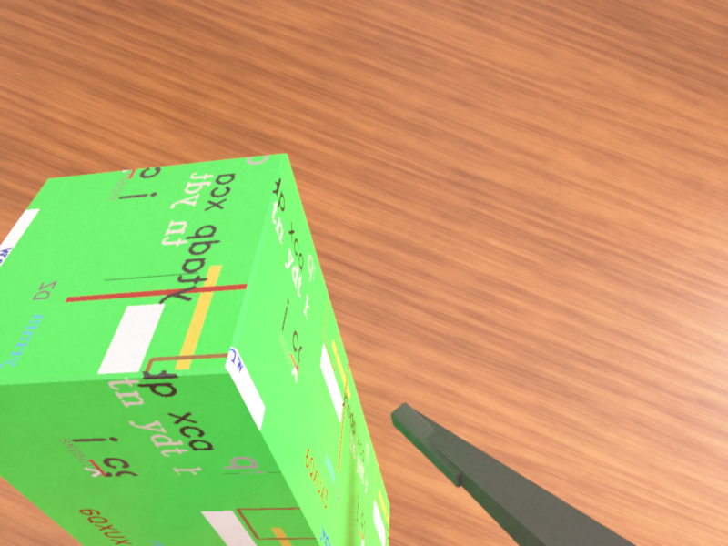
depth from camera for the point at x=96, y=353 About 4.6 inches
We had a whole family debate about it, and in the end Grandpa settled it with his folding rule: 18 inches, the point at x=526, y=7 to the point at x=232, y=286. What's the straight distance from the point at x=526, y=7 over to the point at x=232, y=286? 18 inches
